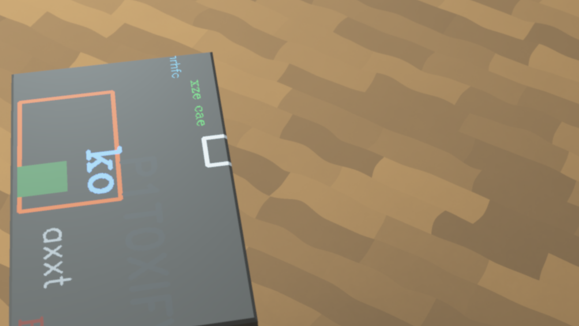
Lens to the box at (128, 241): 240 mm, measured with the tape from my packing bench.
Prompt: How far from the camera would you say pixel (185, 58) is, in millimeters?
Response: 280 mm

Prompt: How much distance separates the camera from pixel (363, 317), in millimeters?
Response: 420 mm

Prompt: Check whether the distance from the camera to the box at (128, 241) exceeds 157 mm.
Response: yep

